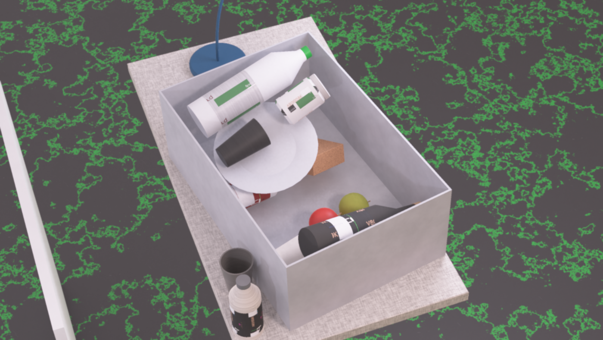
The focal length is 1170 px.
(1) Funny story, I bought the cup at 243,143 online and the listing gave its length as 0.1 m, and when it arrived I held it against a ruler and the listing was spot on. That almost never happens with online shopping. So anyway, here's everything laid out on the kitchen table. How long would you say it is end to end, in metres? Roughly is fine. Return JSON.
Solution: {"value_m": 0.1}
